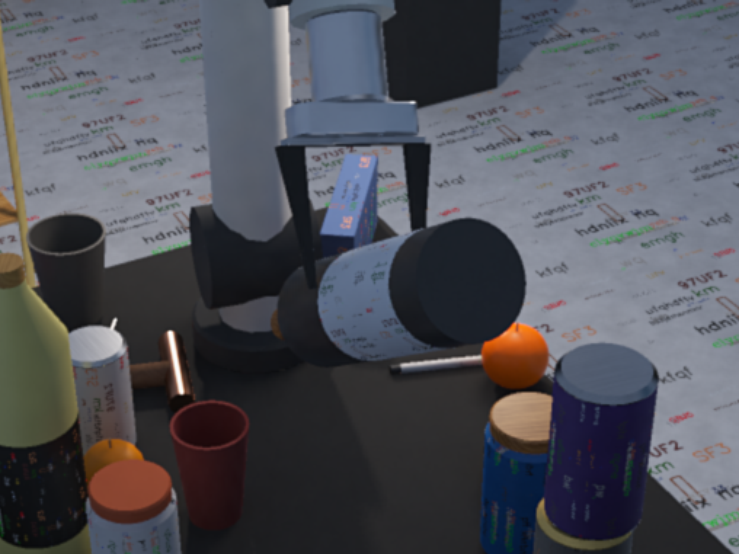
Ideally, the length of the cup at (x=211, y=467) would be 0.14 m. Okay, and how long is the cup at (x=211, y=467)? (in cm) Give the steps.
Distance ~ 155.3 cm
Endpoints: (209, 402), (209, 530)
Size in the image = 530 - 402 = 128 px
Focal length ~ 1690 px
Actual size = distance * size in the image / focal length = 155.3 * 128 / 1690 = 11.8 cm
